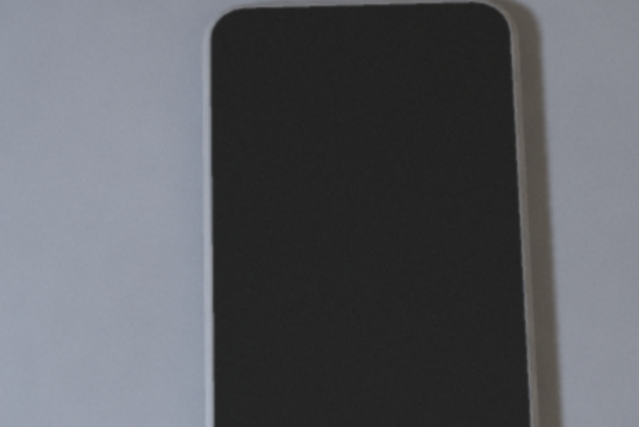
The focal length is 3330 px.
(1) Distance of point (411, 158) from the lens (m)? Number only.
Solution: 0.792
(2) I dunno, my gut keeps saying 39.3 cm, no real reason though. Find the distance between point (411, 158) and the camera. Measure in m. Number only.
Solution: 0.792
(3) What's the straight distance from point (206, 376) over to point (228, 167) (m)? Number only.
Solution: 0.053
